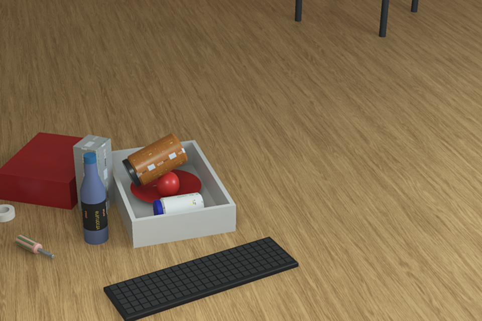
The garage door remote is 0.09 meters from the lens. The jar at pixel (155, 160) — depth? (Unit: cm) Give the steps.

True size: about 15.6 cm
Opposite edges: (128, 174), (182, 145)
Size in pixels = sqrt((182 - 128)^2 + (174 - 145)^2) = 61 px
Focal length: about 850 px
Depth = focal length * true size / size in pixels = 850 * 15.6 / 61 = 217.4 cm
